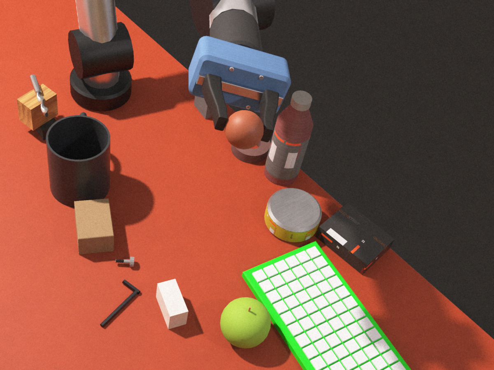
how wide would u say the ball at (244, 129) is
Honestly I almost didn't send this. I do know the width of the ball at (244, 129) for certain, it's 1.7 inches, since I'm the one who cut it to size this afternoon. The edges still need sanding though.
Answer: 1.7 inches.
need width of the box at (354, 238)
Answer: 4.2 inches.
